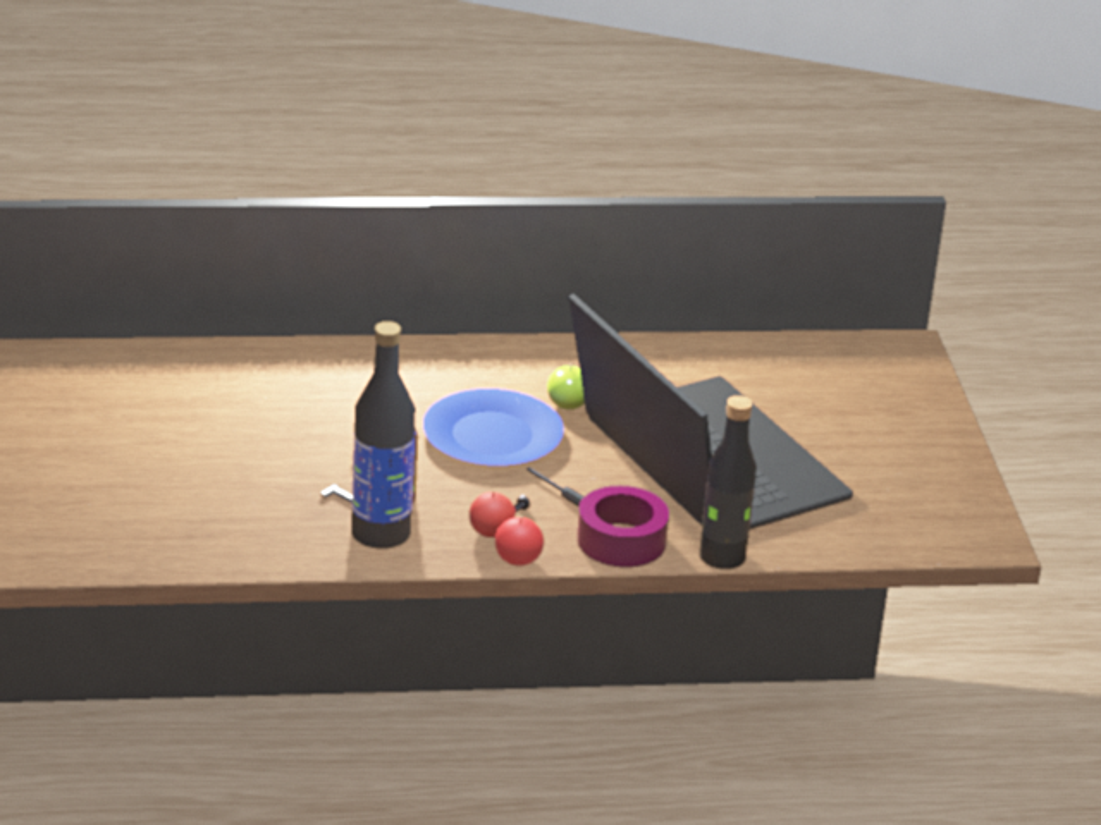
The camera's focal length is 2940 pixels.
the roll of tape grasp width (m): 0.11
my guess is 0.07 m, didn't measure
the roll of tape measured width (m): 0.11
